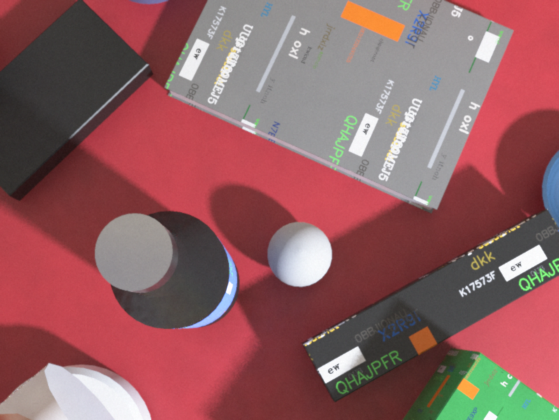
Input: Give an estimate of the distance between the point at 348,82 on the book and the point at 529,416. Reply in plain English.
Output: My estimate is 244 mm.
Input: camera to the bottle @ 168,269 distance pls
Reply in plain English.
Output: Roughly 290 mm.
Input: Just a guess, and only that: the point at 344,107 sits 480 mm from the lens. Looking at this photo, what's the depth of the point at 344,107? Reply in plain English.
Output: Roughly 518 mm from the viewpoint.
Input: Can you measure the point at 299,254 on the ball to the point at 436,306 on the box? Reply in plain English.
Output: Just about 93 mm.
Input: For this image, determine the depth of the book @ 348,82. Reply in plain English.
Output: Estimated at 521 mm.
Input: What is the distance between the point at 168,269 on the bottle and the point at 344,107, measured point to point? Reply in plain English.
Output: Approximately 262 mm.
